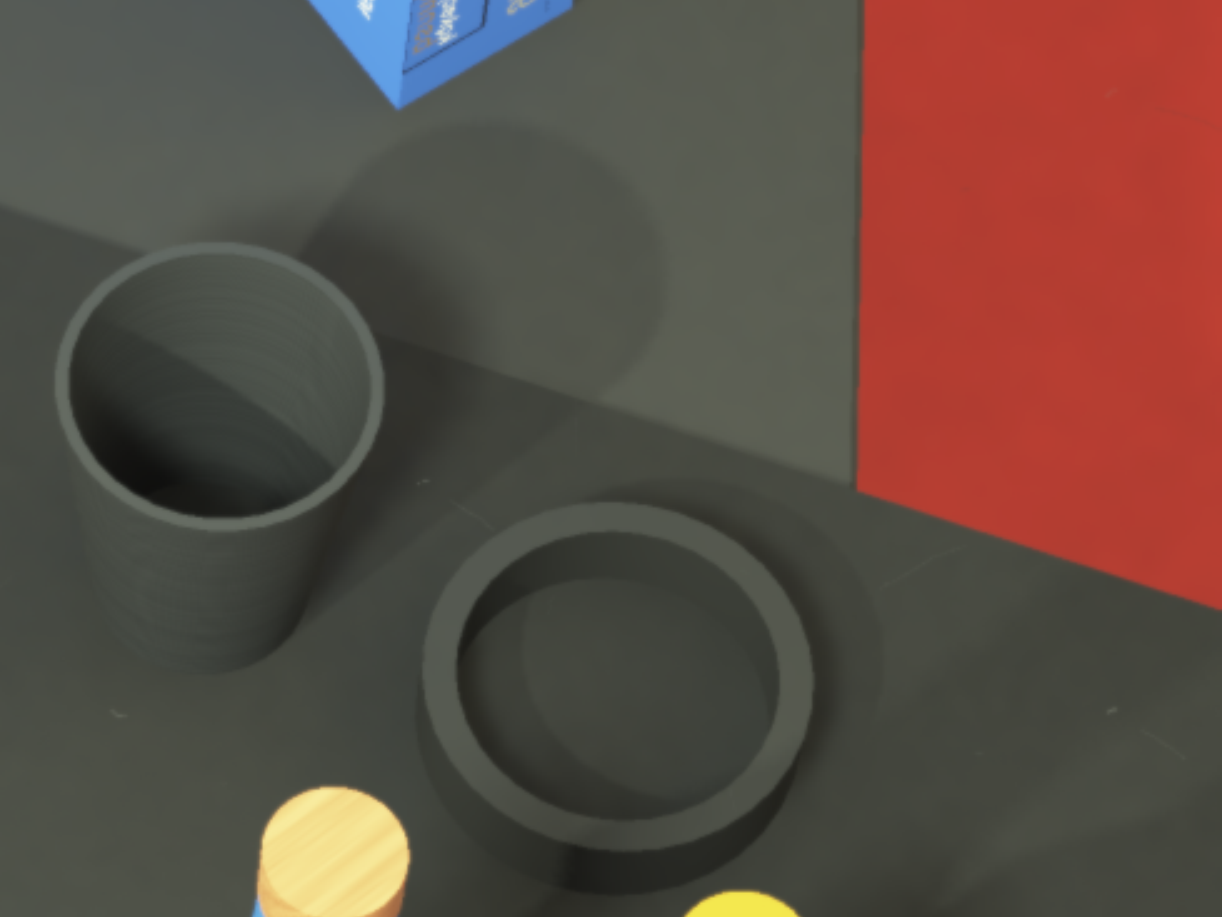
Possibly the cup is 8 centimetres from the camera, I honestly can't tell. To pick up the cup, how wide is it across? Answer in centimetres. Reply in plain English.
Measured across, the cup comes to 7 centimetres.
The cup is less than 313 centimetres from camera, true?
yes
